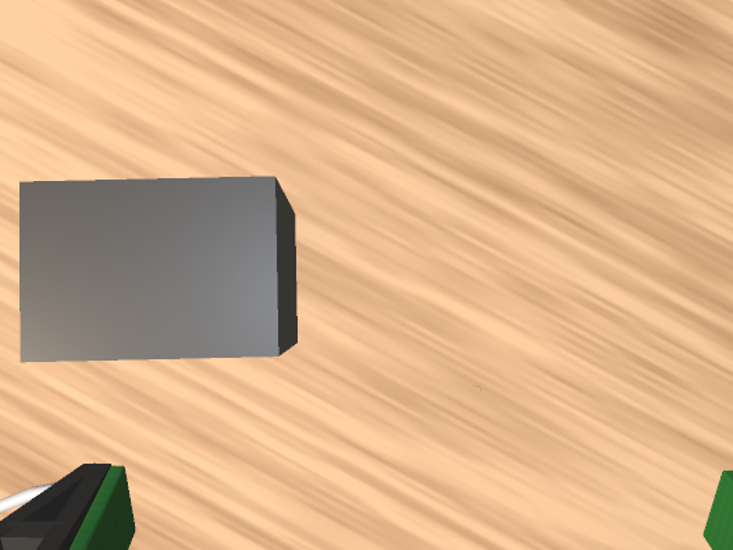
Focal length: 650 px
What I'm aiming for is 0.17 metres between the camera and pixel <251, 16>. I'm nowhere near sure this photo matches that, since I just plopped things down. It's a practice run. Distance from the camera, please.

0.23 metres

